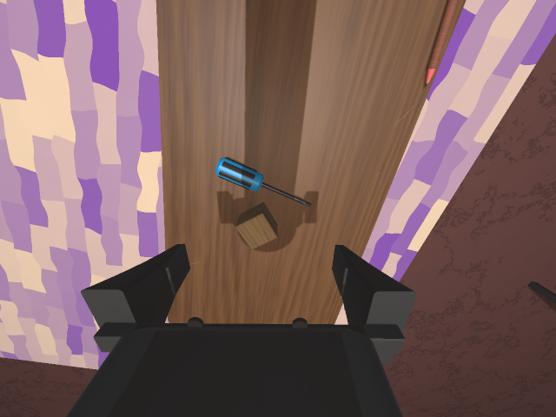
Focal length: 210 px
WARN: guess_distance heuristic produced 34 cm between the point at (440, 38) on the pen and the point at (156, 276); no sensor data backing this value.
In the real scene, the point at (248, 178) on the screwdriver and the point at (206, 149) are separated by 5.8 cm, point to point.
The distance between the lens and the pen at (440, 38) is 19 cm.
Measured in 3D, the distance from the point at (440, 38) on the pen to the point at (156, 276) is 28.7 cm.
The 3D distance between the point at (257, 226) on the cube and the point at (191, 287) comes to 16 cm.
